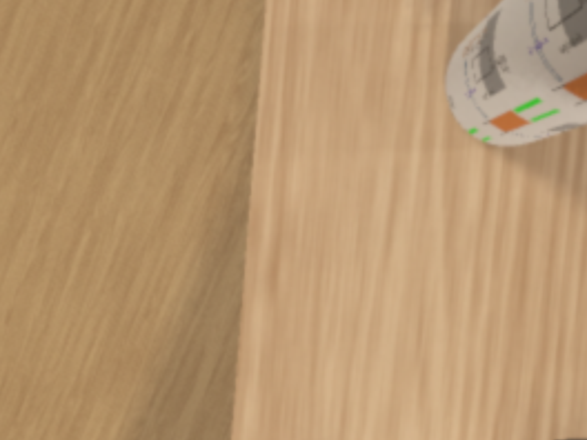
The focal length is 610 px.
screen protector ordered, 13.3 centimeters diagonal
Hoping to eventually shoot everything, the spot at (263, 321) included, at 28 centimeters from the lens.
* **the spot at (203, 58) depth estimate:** 95.8 centimeters
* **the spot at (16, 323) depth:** 95.3 centimeters
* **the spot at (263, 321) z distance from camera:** 27.2 centimeters
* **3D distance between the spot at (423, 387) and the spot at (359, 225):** 7.8 centimeters
